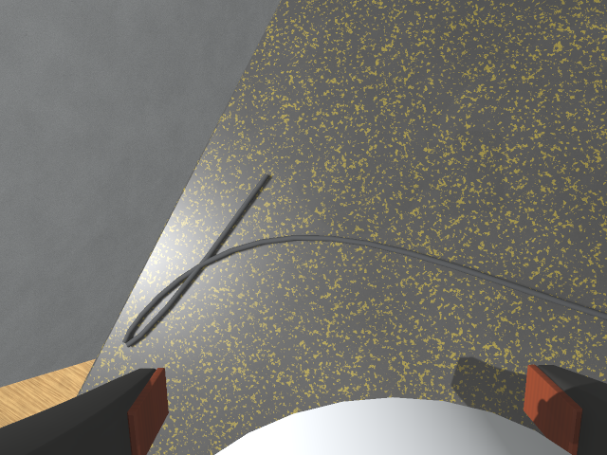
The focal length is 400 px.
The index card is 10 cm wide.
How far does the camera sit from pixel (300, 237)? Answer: 23 cm
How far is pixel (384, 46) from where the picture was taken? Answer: 24 cm
